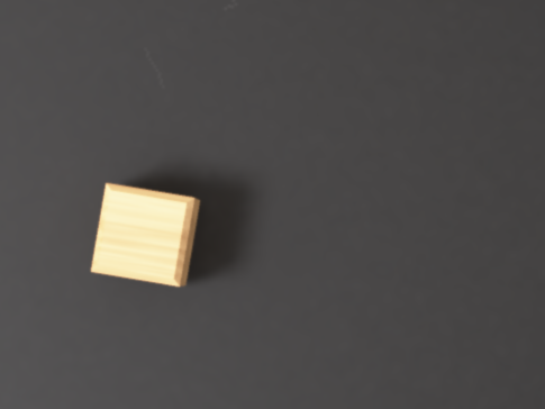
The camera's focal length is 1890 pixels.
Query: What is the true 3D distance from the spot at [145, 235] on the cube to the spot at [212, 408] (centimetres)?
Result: About 4.7 cm.
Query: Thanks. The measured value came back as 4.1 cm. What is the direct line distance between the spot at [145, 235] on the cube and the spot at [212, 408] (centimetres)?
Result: It comes to 4.1 cm.
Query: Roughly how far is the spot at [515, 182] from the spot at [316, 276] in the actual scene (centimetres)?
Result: I get 4.5 cm.
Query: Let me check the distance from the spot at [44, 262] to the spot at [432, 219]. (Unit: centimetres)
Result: 8 cm
